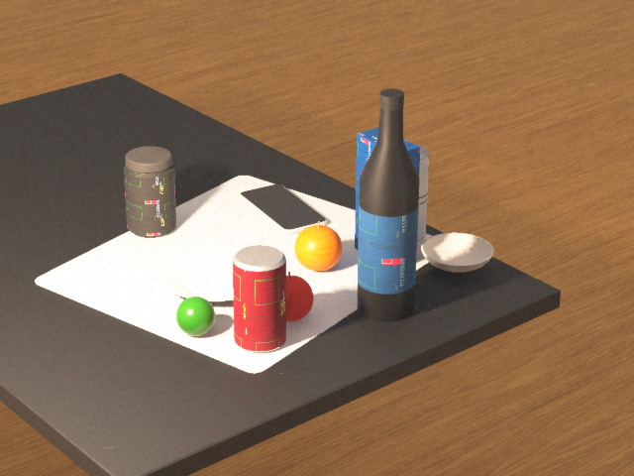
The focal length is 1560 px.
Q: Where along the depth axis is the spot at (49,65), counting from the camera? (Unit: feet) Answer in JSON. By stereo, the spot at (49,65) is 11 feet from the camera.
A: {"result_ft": 11}
